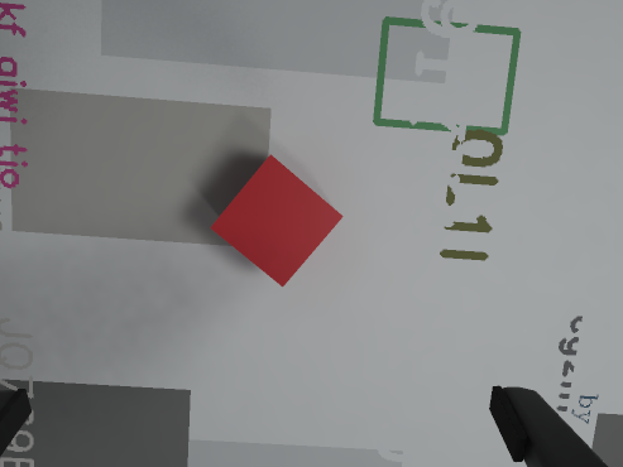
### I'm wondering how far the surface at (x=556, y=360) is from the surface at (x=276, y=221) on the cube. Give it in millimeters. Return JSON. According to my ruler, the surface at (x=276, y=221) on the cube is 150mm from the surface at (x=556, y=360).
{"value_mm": 150}

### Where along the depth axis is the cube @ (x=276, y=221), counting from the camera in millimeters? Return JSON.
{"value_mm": 208}

